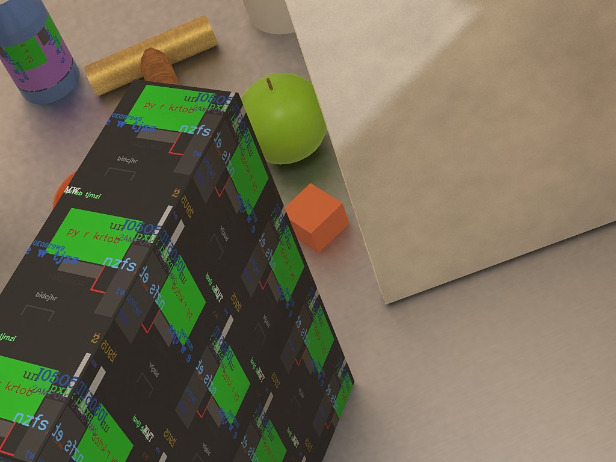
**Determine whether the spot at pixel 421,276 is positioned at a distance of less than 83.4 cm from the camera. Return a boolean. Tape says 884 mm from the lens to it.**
False

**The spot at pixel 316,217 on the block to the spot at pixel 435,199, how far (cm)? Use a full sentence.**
Going straight from the spot at pixel 316,217 on the block to the spot at pixel 435,199 covers 14.6 cm.

